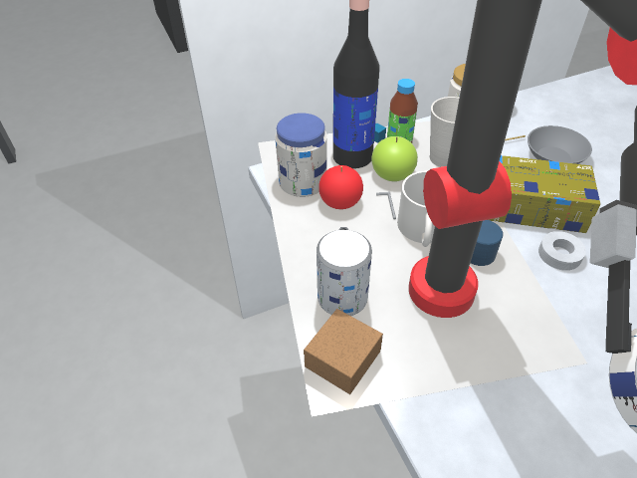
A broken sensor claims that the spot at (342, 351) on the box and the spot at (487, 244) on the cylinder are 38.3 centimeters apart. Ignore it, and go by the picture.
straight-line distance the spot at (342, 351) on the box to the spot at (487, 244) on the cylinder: 28 centimeters
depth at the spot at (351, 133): 94 centimeters
